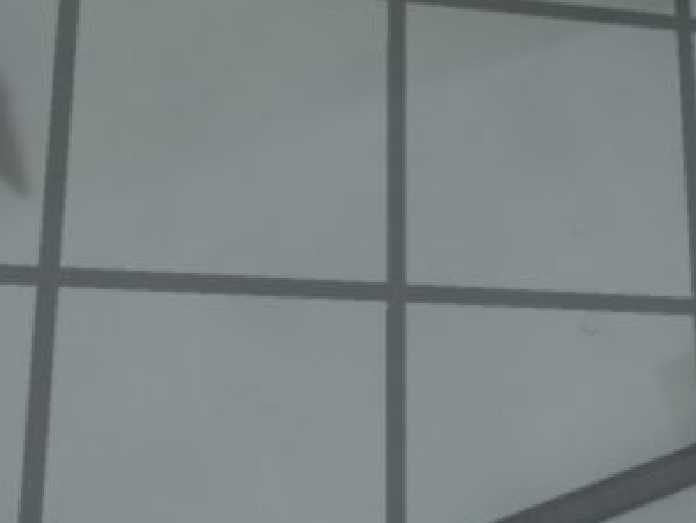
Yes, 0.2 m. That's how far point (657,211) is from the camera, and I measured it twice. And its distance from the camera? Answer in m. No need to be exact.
0.2
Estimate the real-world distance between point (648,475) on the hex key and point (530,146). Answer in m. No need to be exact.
0.05
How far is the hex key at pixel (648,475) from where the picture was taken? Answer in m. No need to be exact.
0.18
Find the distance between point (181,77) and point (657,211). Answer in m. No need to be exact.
0.08
